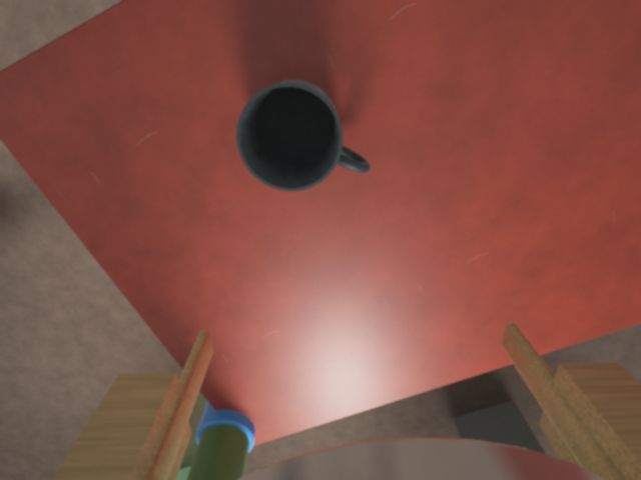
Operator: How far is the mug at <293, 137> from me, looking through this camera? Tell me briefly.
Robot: Approximately 39.8 cm.
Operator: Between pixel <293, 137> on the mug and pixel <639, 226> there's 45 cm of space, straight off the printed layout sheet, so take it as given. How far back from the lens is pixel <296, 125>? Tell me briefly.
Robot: The camera is 41.3 cm from pixel <296, 125>.
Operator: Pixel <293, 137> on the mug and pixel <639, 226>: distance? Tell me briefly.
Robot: 45 cm
